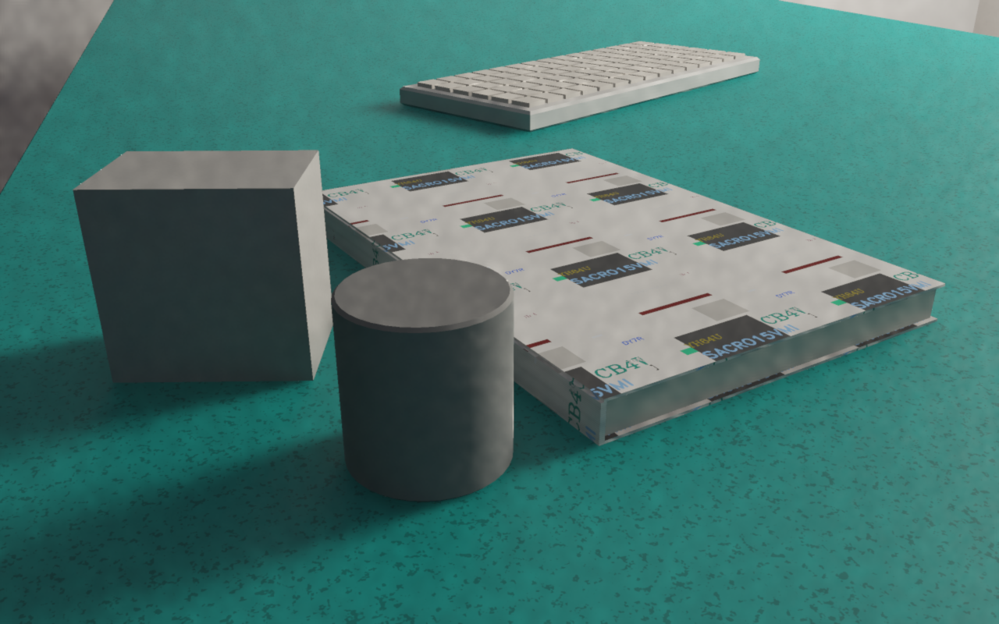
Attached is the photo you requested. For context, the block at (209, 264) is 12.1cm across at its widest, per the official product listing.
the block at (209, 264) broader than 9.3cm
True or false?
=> true
